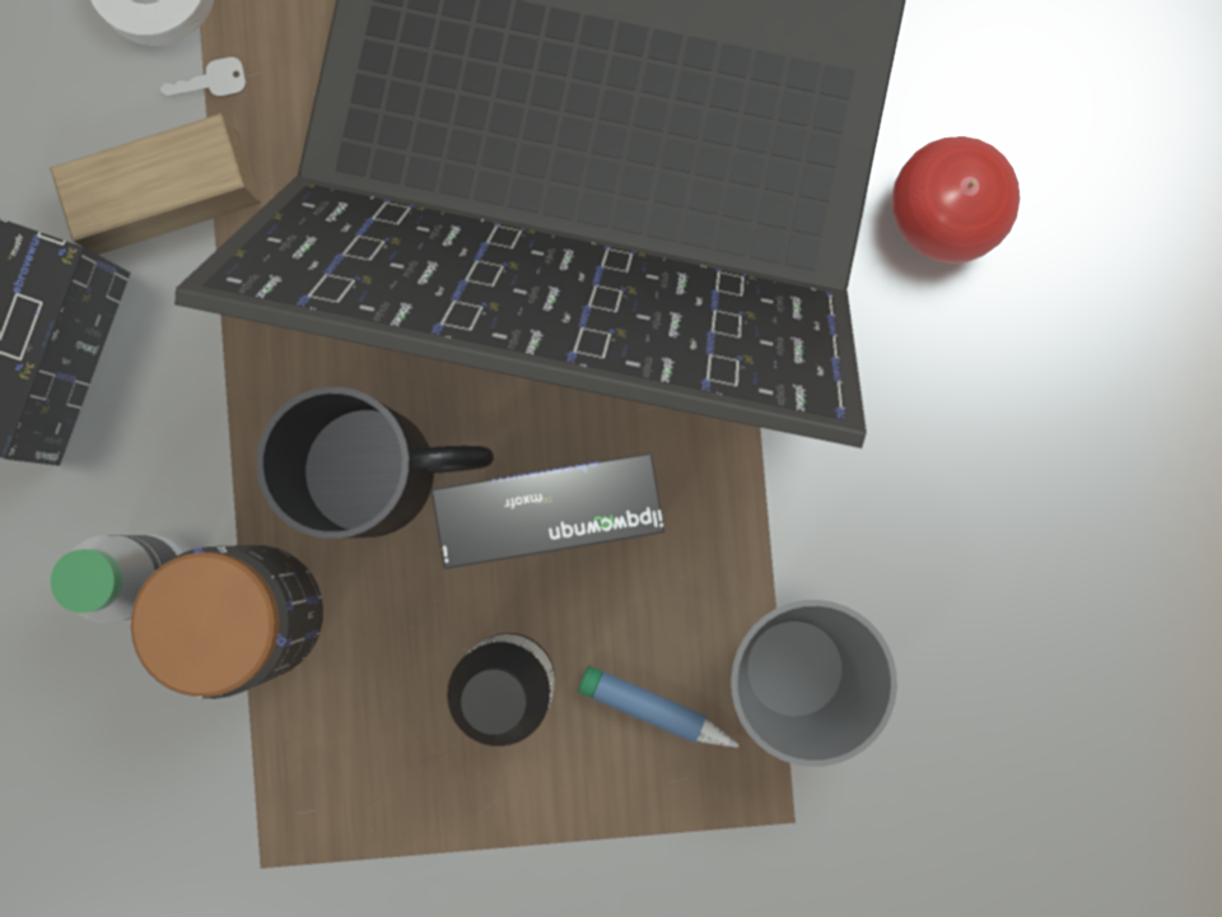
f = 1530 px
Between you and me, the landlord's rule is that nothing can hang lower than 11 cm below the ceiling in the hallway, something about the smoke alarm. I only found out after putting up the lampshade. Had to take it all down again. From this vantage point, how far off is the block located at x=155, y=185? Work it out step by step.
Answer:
Physical size ≈ 9.7 cm
Endpoints: (63, 214), (245, 156)
Apparent size = √((245 − 63)² + (214 − 156)²) = 191 px
Depth = focal length × physical size / apparent size = 1530 × 9.7 / 191 = 77.7 cm
